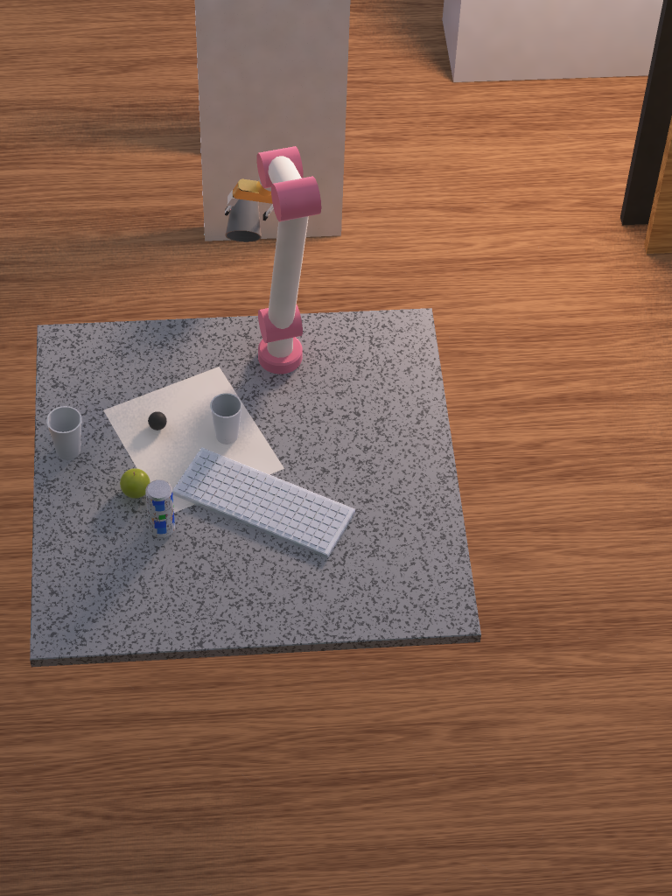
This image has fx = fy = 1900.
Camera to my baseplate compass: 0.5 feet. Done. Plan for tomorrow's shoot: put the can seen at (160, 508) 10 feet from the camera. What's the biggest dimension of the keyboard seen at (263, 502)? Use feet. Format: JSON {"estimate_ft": 1.2}
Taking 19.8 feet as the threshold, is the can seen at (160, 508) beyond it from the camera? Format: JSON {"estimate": false}
